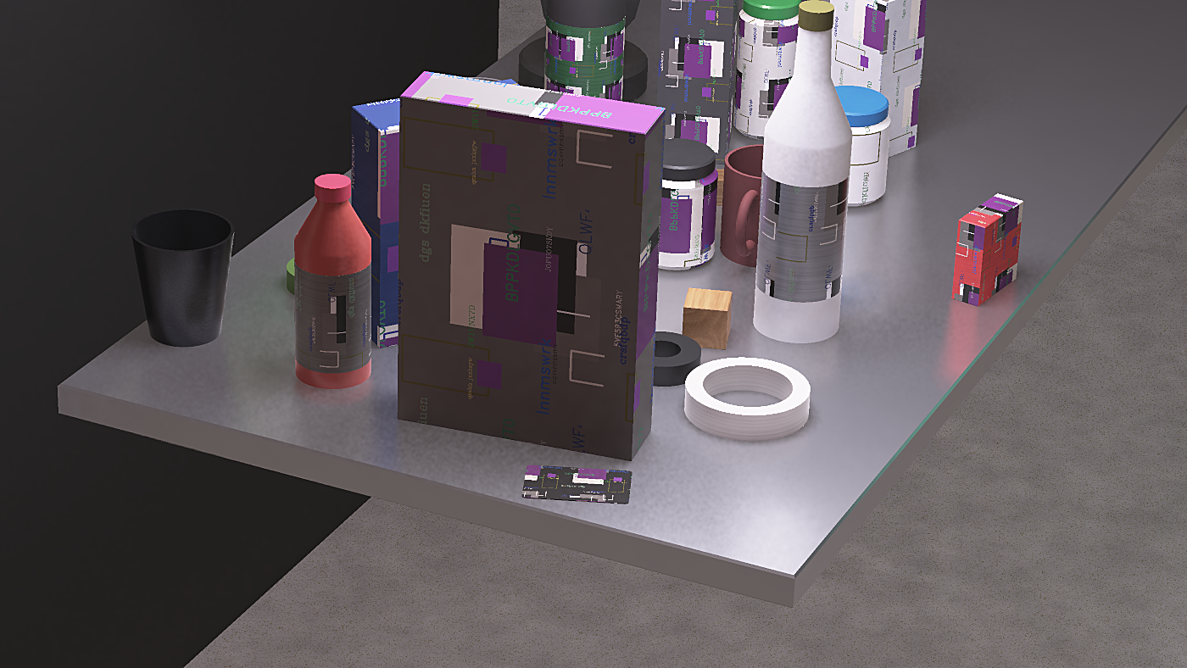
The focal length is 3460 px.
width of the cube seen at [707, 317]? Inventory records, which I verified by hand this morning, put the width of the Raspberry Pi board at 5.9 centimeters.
4 centimeters
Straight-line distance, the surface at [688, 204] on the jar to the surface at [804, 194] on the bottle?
18 centimeters
